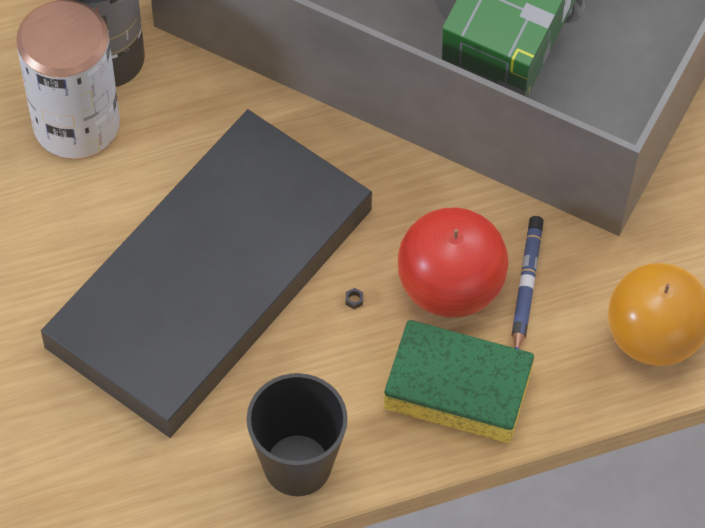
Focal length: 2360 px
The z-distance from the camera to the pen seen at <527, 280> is 1.7 m.
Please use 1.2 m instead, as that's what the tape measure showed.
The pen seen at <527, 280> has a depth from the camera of 1.2 m.
